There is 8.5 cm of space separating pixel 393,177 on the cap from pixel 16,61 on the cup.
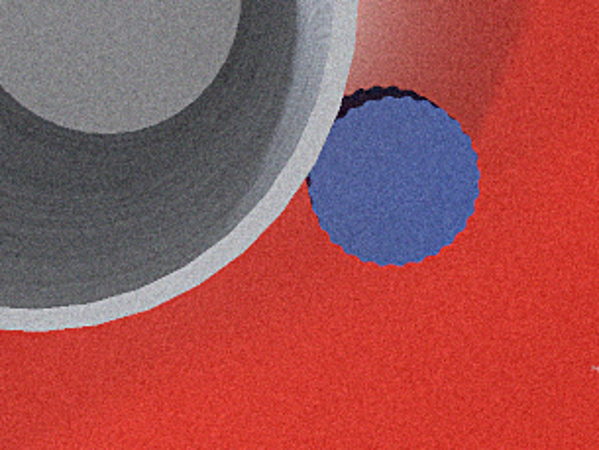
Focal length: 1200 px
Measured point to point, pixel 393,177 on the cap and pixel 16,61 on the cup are 8.5 cm apart.
